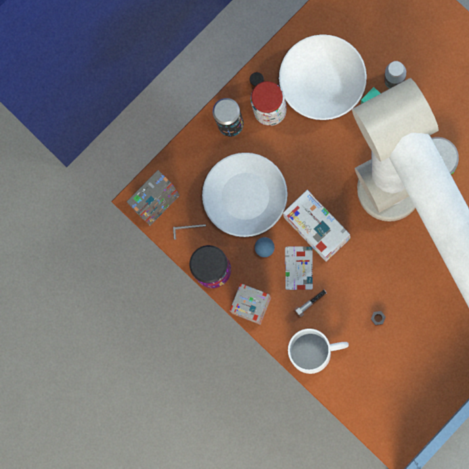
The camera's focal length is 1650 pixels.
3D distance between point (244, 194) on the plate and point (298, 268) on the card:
0.19 m
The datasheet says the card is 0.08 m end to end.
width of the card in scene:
0.05 m
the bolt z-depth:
3.12 m
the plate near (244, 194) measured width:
0.16 m
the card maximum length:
0.08 m
